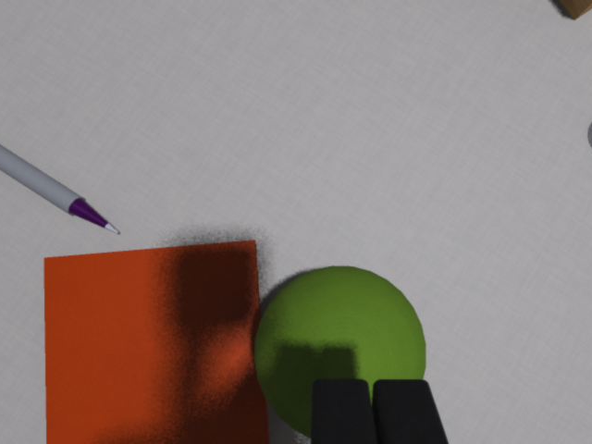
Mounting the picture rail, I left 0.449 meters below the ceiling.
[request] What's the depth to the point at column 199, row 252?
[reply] 0.185 meters
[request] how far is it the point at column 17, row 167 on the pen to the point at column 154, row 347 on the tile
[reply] 0.088 meters
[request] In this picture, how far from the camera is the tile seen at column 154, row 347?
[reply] 0.181 meters
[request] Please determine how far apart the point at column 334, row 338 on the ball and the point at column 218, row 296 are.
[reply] 0.067 meters
